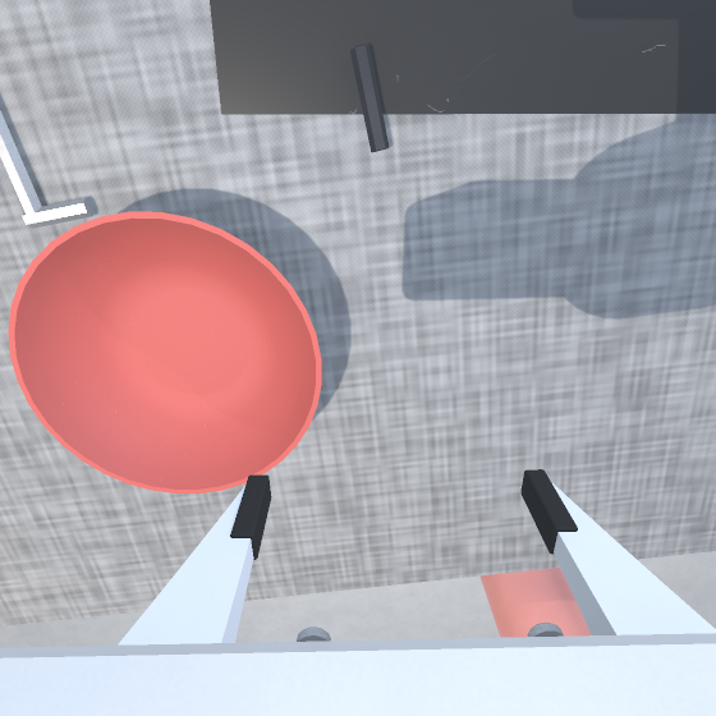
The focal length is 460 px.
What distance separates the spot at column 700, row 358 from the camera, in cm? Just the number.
29.8

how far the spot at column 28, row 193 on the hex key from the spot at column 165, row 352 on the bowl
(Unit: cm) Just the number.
10.7

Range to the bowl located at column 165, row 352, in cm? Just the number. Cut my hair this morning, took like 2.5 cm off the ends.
28.2

